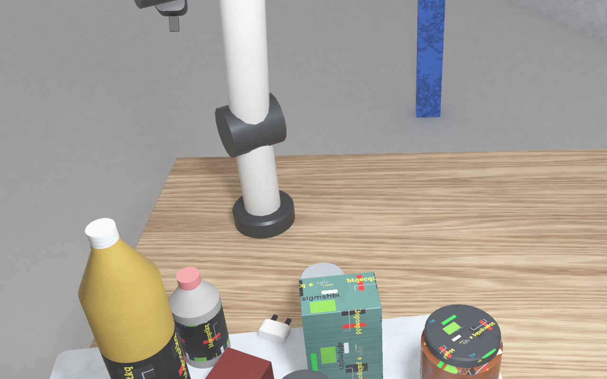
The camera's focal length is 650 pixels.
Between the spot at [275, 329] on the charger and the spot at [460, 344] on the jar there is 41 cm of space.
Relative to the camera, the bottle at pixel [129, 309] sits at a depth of 90 cm.
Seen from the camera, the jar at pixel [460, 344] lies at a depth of 94 cm.
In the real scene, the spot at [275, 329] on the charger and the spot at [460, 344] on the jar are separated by 41 cm, point to point.
